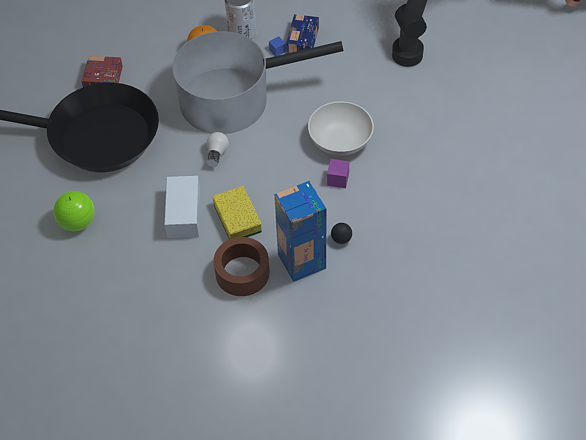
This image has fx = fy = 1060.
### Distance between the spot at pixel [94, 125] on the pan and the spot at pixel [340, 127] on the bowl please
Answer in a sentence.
The distance is about 0.54 m.

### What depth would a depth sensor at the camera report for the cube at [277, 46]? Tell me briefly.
Around 2.41 m.

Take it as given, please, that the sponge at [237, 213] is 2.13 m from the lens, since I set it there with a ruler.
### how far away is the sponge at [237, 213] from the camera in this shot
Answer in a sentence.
The camera is 2.13 m from the sponge at [237, 213].

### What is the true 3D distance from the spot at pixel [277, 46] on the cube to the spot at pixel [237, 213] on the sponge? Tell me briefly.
0.47 m

